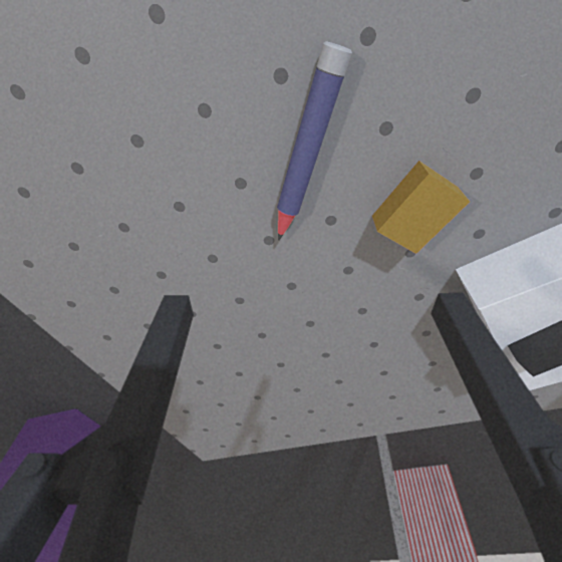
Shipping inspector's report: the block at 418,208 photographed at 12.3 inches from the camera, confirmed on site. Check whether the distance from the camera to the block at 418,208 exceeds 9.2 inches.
yes
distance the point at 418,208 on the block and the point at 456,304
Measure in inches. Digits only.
7.5
